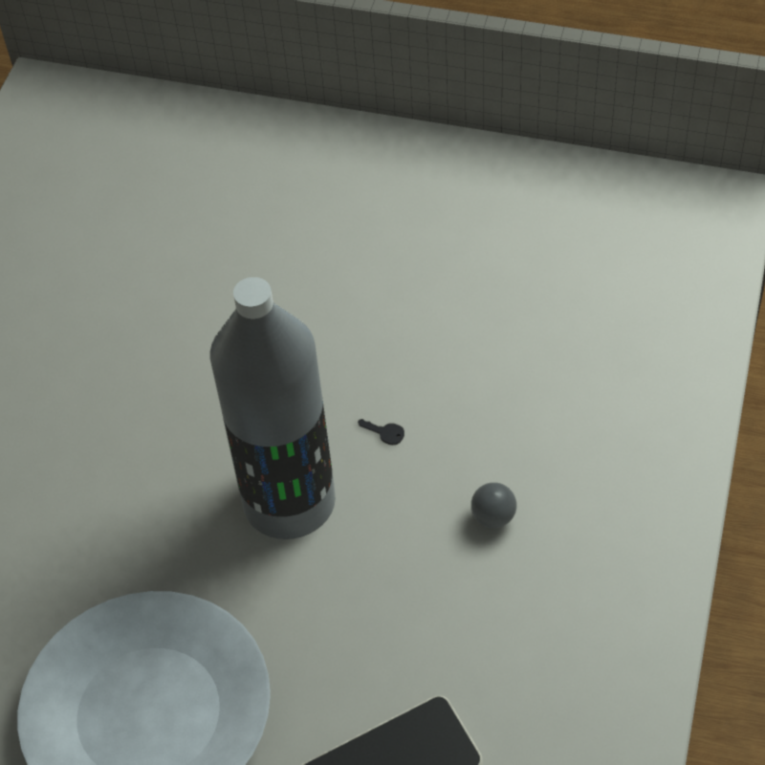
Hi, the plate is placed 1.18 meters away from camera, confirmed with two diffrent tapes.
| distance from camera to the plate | 1.18 meters |
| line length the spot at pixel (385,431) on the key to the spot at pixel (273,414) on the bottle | 0.2 meters |
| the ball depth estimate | 1.23 meters |
